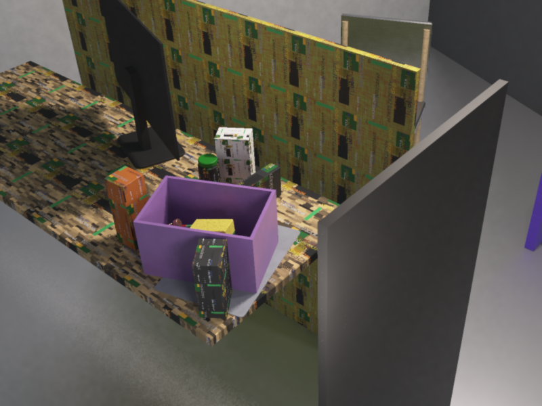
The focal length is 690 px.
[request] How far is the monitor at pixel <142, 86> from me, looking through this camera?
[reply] Approx. 2.07 m.
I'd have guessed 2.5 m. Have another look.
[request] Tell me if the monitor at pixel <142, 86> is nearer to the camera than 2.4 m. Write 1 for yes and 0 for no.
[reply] 1
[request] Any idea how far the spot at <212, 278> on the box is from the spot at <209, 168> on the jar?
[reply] Approx. 0.5 m.
